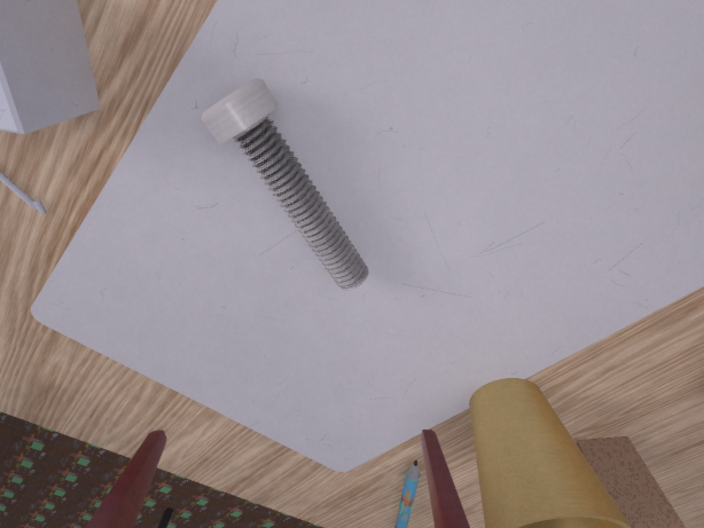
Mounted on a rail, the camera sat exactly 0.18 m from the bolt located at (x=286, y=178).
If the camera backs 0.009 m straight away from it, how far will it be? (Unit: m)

Going by the figure you gave, it's 0.189 m.

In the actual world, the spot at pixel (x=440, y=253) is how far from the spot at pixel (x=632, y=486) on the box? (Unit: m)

Straight line: 0.273 m.

